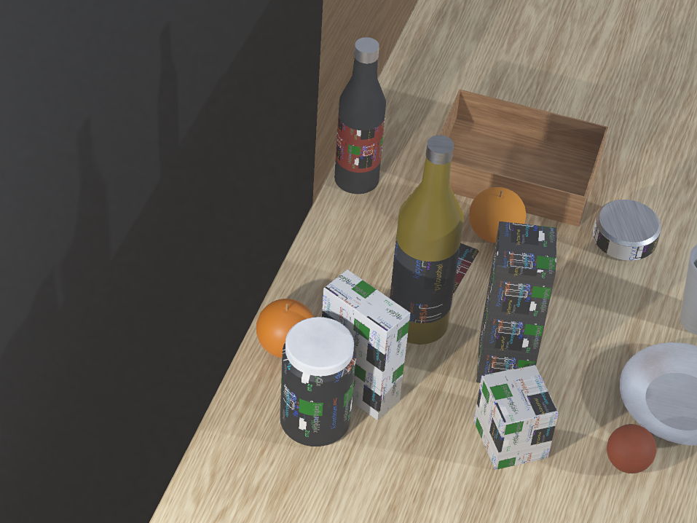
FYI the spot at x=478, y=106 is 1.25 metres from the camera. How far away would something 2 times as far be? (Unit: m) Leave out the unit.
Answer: 2.5
